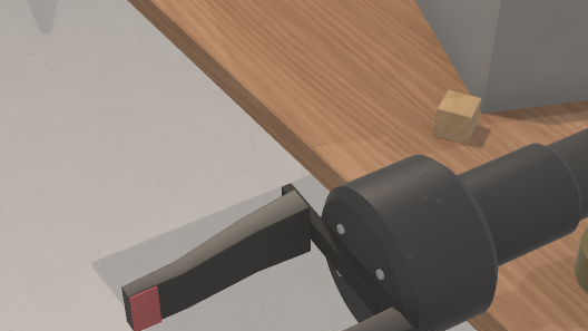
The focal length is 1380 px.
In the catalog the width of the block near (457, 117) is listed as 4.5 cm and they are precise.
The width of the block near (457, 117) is 4.5 cm.
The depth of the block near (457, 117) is 148.8 cm.
